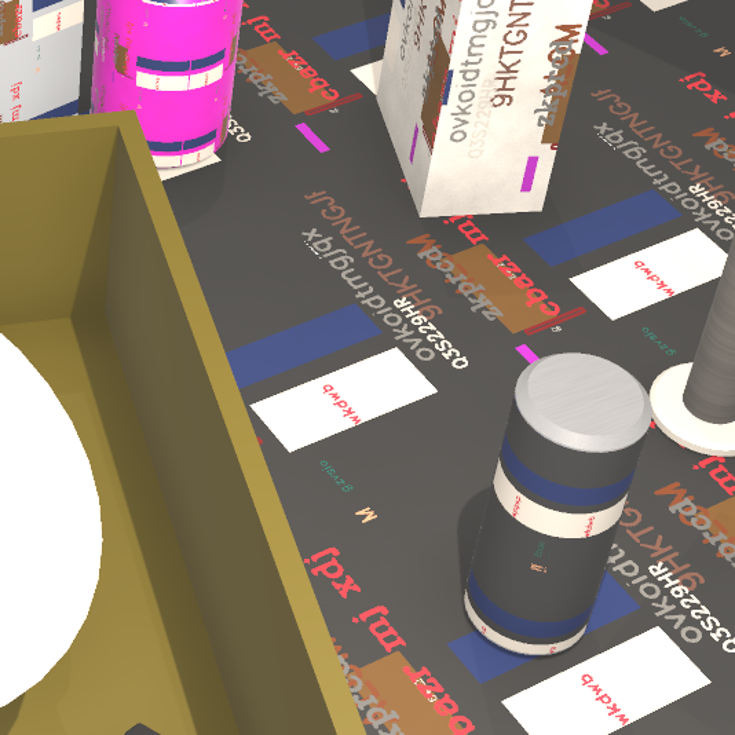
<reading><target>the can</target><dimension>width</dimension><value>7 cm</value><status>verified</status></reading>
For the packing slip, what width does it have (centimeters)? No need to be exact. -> 7
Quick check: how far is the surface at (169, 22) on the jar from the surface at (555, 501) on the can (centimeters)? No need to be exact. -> 46
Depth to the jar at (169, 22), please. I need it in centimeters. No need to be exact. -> 151
